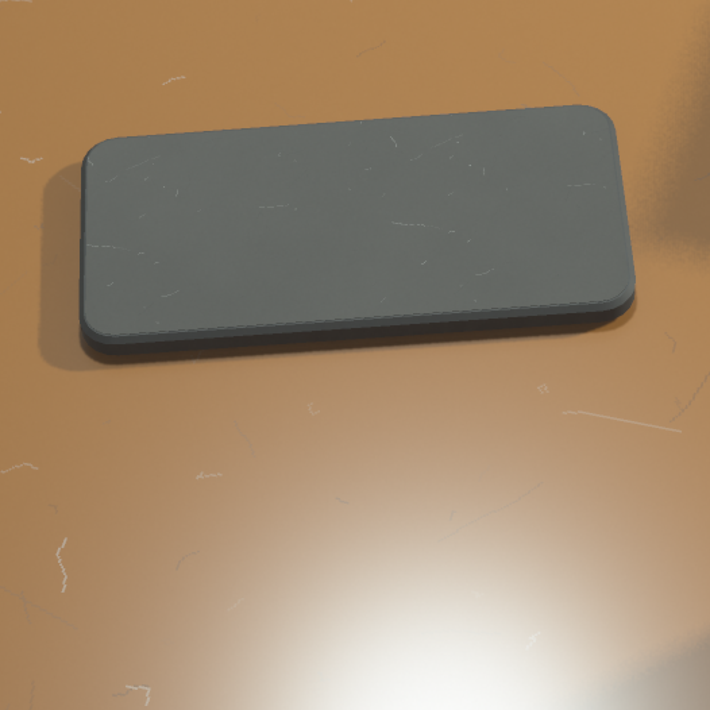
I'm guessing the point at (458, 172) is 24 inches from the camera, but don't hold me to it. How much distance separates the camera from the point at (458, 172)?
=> 28.3 inches.
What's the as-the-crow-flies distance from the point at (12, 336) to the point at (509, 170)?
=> 5.6 inches.
